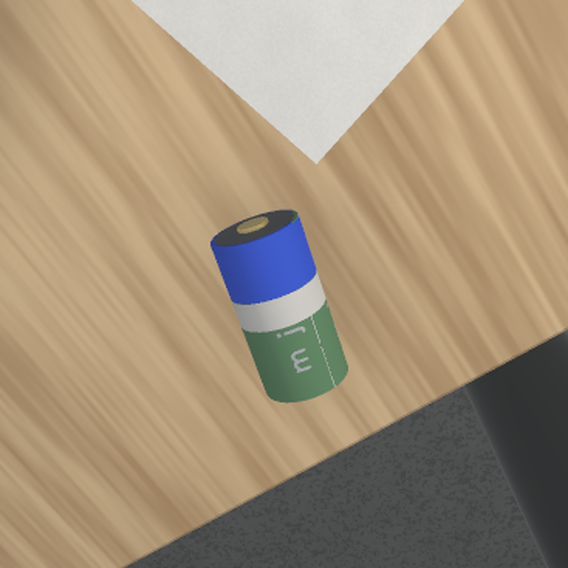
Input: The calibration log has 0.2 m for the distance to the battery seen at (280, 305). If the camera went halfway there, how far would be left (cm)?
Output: 10 cm.
